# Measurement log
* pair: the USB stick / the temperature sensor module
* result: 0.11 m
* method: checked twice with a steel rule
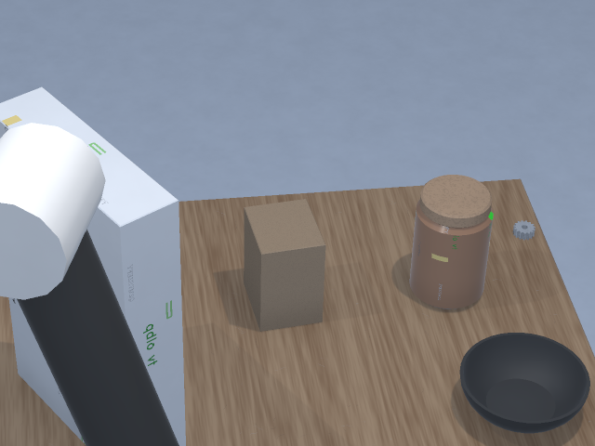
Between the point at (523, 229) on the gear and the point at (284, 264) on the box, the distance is 0.3 m.
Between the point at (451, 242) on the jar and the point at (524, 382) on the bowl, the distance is 0.15 m.
